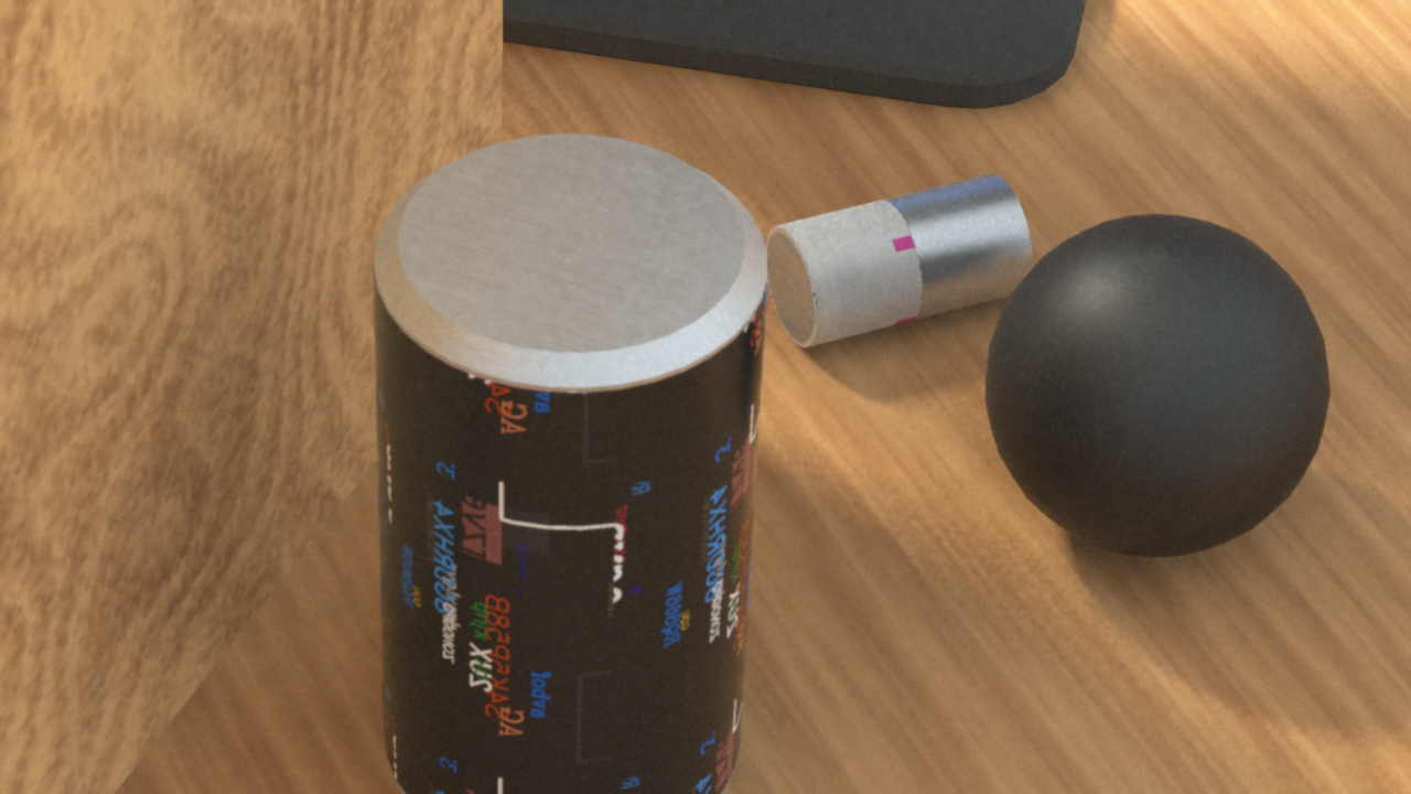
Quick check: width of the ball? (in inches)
2.6 in wide.
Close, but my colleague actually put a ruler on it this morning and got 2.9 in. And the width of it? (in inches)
No need to estimate: it's 2.9 in.
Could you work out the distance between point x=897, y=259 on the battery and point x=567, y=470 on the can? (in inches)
8.2 in
